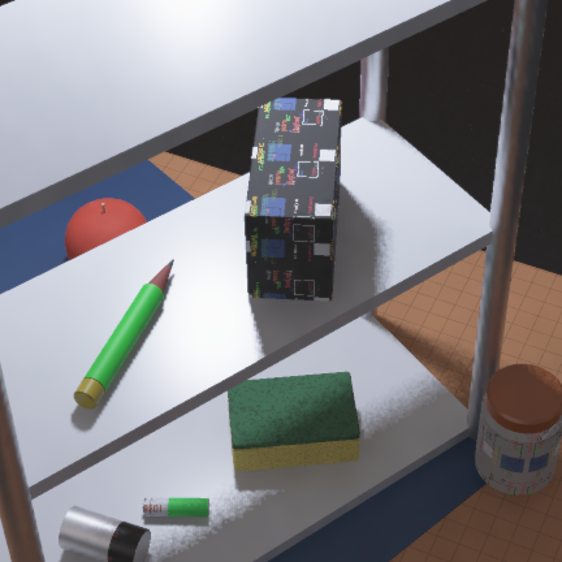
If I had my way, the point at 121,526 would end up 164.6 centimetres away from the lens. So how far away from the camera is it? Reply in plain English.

113.9 centimetres.

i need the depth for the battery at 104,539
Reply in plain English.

Somewhere near 113.3 centimetres.

